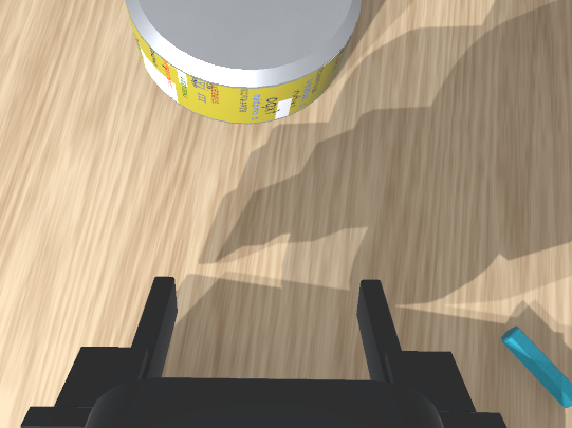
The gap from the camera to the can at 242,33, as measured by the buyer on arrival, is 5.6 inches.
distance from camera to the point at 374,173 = 6.5 inches
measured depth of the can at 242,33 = 5.6 inches
